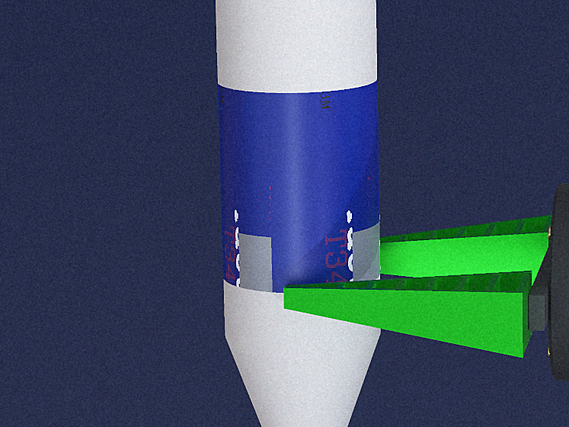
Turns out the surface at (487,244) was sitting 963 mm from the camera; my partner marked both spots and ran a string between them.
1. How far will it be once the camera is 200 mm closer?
763 mm
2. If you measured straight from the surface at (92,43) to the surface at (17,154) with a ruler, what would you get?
About 128 mm
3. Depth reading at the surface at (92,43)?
About 2015 mm
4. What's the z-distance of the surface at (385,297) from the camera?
About 891 mm
